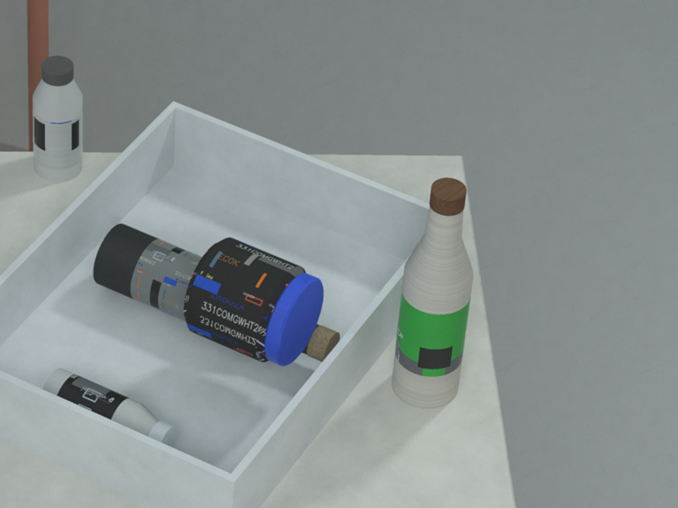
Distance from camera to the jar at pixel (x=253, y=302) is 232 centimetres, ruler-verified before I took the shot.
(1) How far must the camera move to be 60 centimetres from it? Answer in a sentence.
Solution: That comes to 172 centimetres.
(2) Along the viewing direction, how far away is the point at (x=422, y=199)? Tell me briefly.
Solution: Depth: 263 centimetres.
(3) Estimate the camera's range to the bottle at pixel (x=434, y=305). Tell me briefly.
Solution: 233 centimetres.
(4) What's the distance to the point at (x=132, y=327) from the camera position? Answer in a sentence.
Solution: It's 247 centimetres away.
